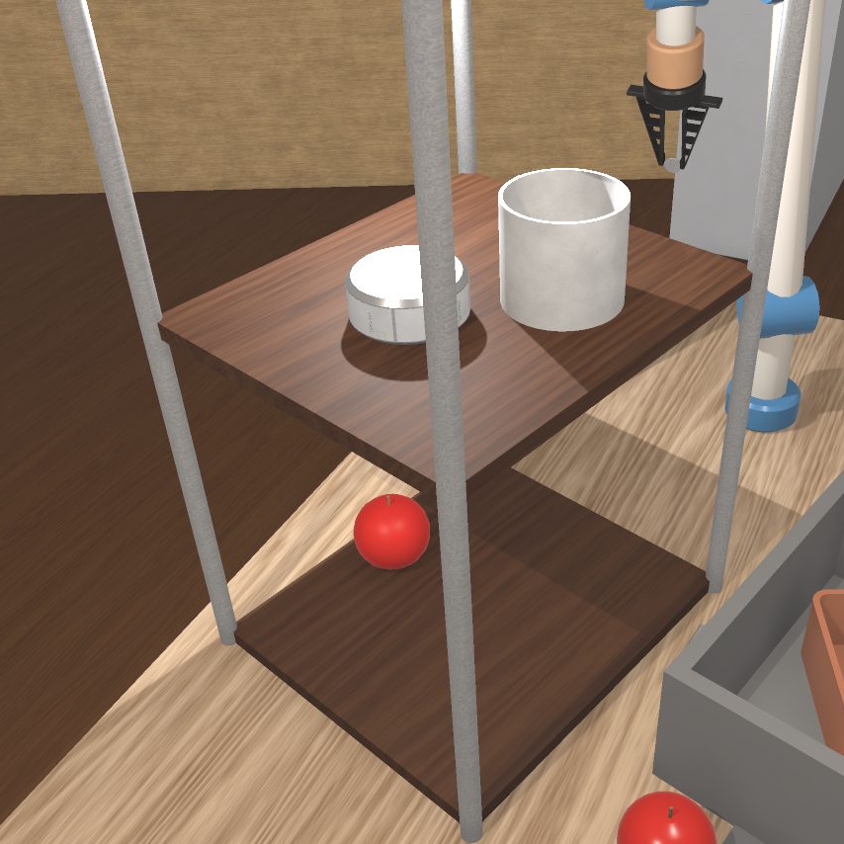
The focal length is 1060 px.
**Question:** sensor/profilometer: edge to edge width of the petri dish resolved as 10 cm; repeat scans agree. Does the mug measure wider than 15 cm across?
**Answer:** No

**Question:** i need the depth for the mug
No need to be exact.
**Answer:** The depth is 68 cm.

